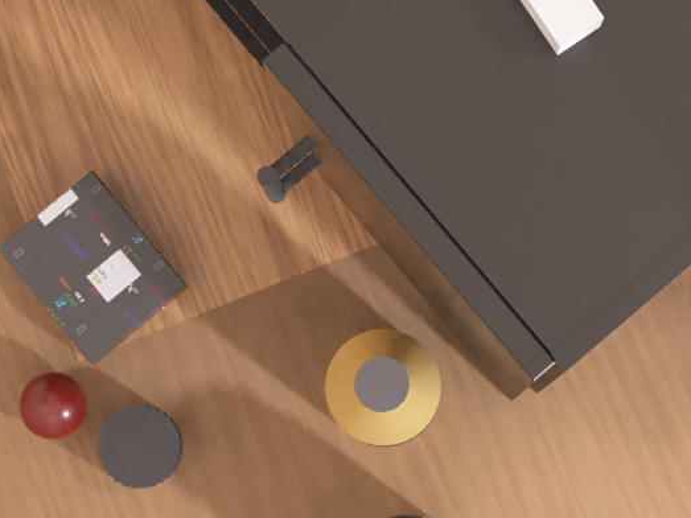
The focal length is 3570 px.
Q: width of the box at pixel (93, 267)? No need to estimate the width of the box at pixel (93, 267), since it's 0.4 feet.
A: 0.4 feet.
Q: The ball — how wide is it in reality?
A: 0.2 feet.
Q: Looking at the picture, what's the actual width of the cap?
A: 0.2 feet.
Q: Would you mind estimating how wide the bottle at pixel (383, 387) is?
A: 0.3 feet.
